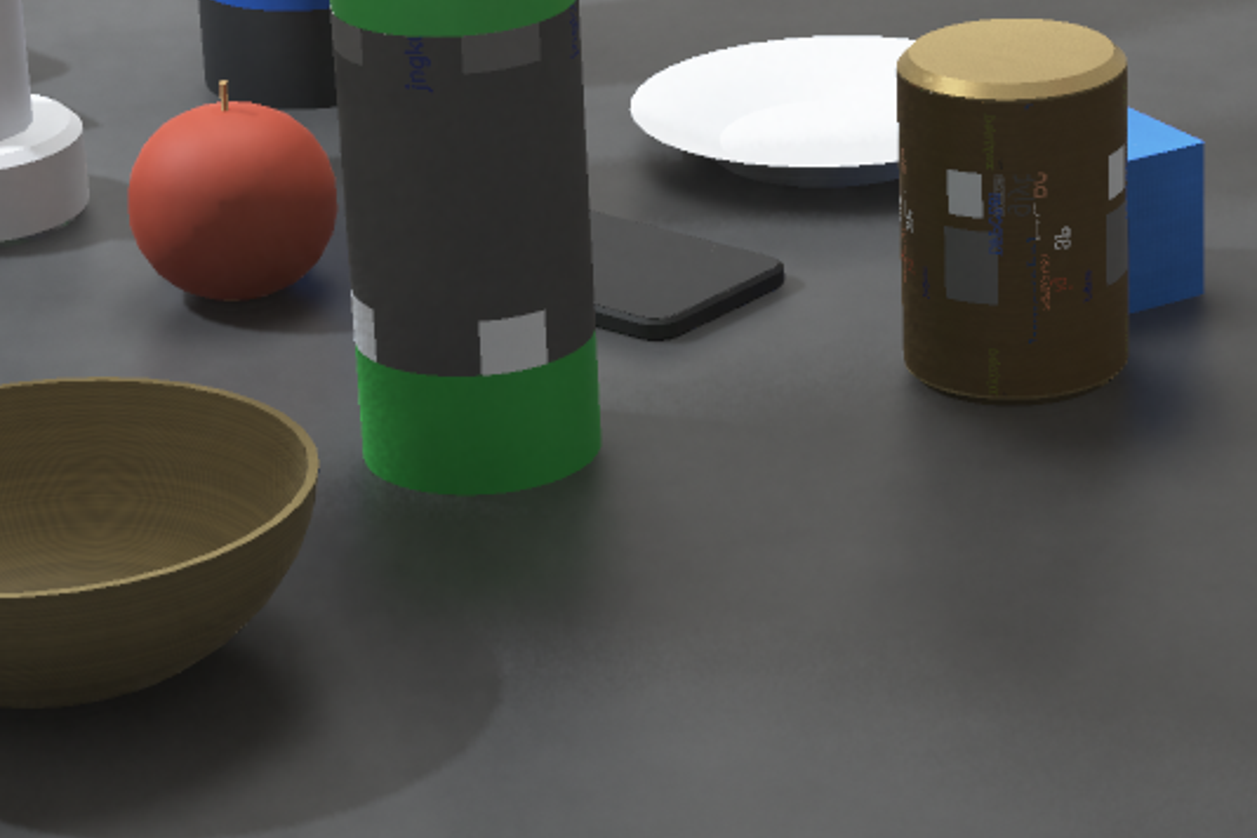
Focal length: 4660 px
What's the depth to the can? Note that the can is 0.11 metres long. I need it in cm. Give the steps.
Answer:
Actual size = 11.0 cm (your figure)
Edges: (1011, 19), (1015, 405)
Apparent size = sqrt((1015 - 1011)^2 + (405 - 19)^2) = 386 px
Depth = focal length * actual size / apparent size = 4660 * 11.0 / 386 = 132.8 cm
